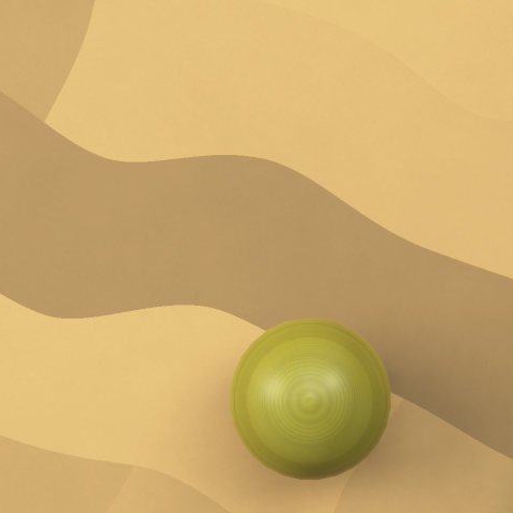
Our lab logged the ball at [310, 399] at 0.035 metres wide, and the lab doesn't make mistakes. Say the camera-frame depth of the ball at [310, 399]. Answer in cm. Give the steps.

True size ≈ 3.5 cm, as given
Edges: (230, 399), (390, 399)
Apparent size = 390 − 230 = 160 px
Focal length ≈ 1460 px
Depth = focal length × true size ÷ apparent size = 1460 × 3.5 ÷ 160 = 31.9 cm
